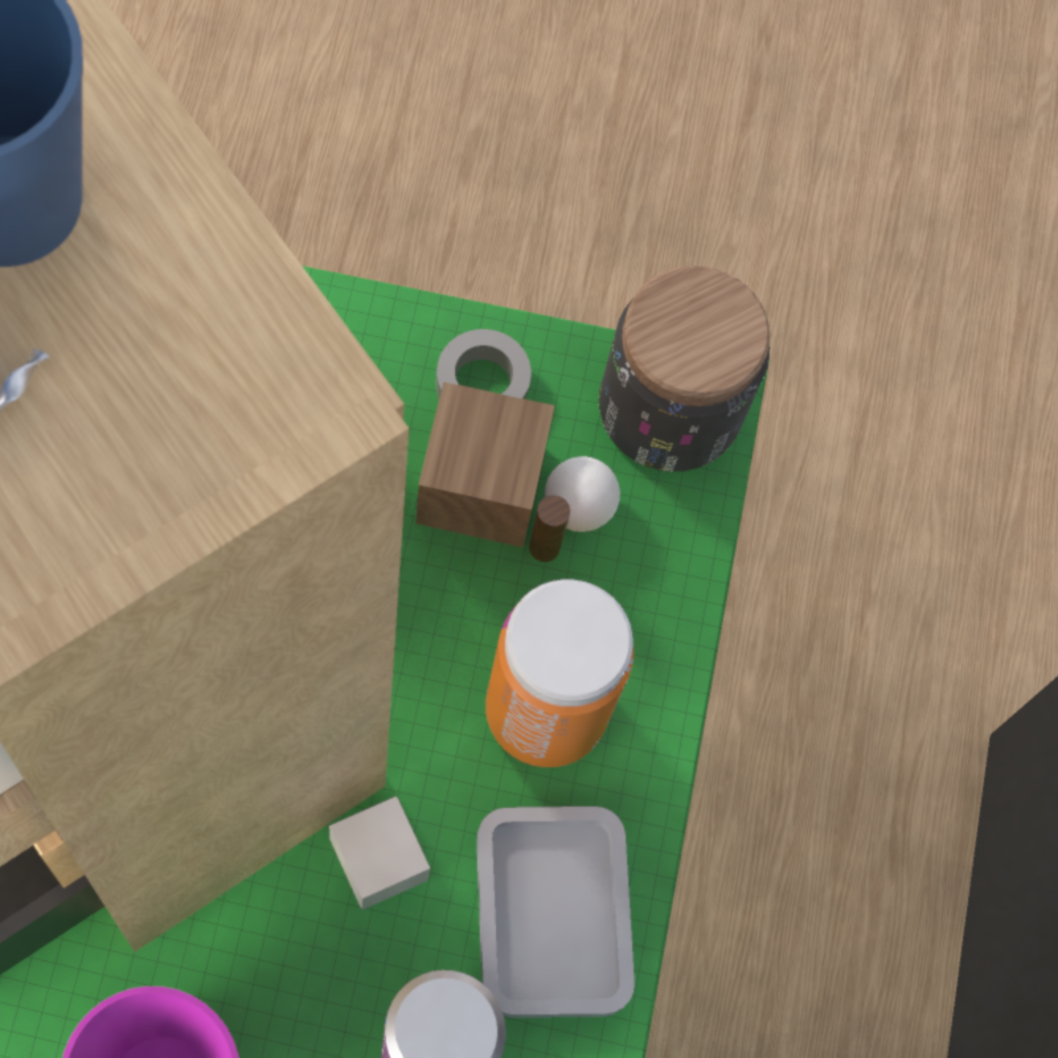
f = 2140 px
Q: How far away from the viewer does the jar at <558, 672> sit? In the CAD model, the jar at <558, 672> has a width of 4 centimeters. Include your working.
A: Actual span = 4.0 cm, as given
Edge pixels: (496, 653), (619, 694)
Apparent span = sqrt((619 - 496)^2 + (694 - 653)^2) = 130 px
Distance = focal length * actual span / apparent span = 2140 * 4.0 / 130 = 65.8 cm
